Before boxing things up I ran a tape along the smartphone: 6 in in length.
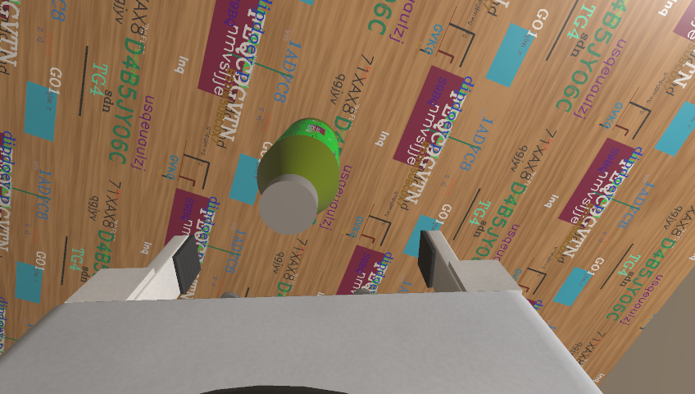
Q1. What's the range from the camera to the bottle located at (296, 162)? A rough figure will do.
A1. about 8 in

